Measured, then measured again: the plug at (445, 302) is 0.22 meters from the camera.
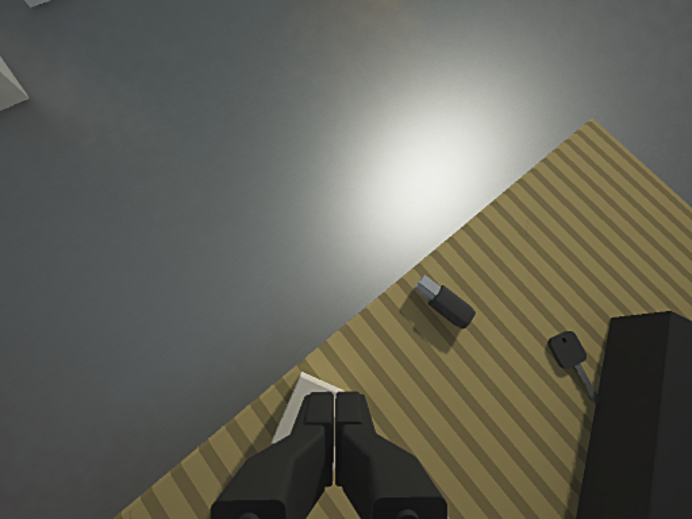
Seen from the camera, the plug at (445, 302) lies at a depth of 0.22 meters.
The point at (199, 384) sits 1.03 meters from the camera.
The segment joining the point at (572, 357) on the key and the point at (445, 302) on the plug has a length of 0.11 meters.
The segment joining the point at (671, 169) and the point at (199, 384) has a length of 2.4 meters.
